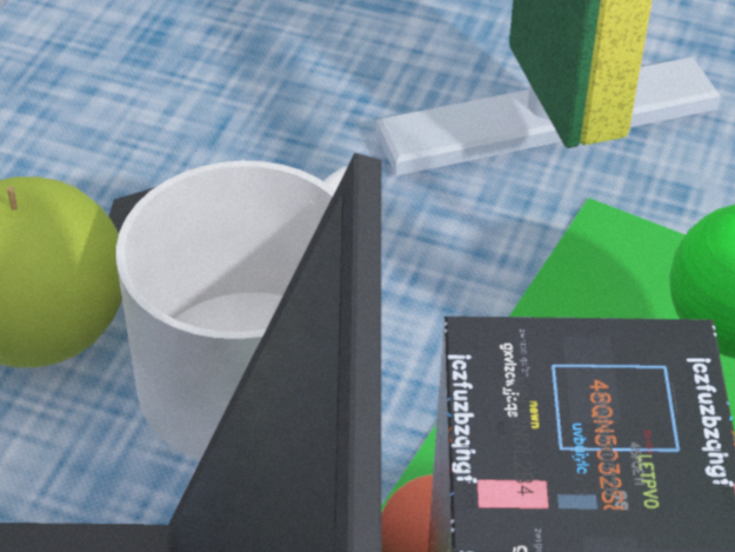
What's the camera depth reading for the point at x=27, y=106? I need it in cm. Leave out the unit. 73.6
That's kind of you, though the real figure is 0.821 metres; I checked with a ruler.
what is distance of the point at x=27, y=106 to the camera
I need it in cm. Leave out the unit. 82.1
